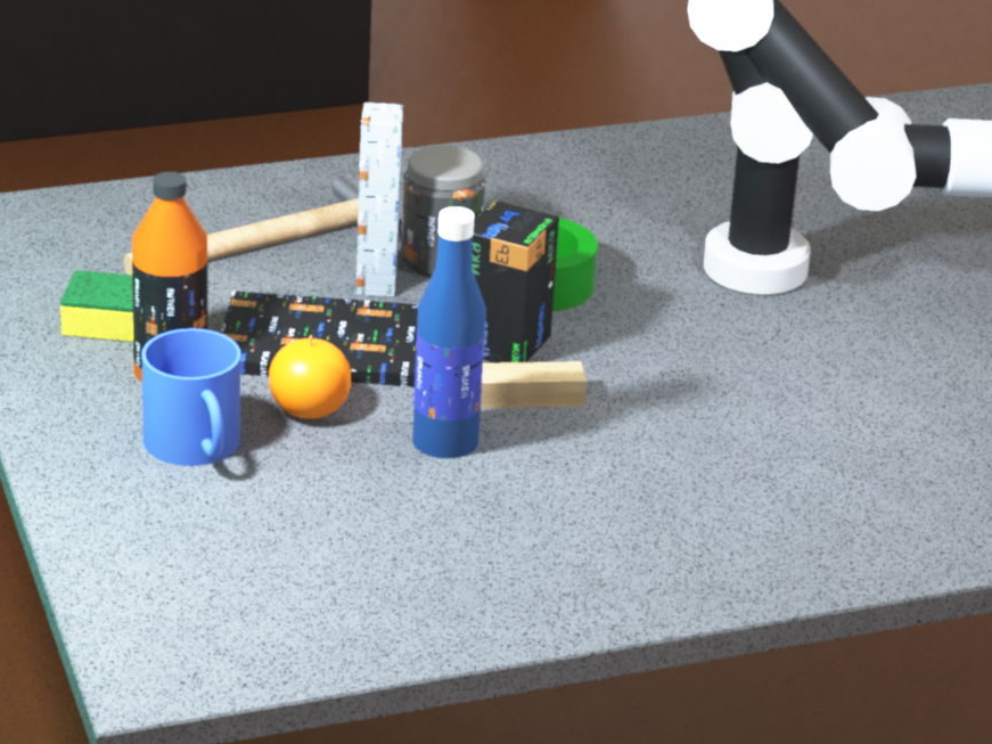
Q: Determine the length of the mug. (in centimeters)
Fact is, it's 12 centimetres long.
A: 12 centimetres
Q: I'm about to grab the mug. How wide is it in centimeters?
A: 8 centimetres
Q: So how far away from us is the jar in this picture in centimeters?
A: 260 centimetres
